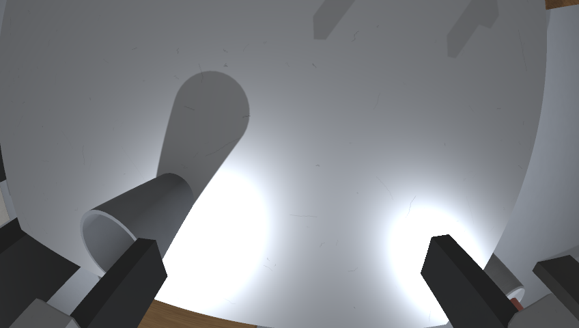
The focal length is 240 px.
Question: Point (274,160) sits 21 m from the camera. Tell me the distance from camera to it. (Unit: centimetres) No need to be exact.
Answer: That 21 m doesn't fit this picture. I'd estimate 21 cm.

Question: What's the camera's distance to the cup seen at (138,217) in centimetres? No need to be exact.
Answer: 14 cm

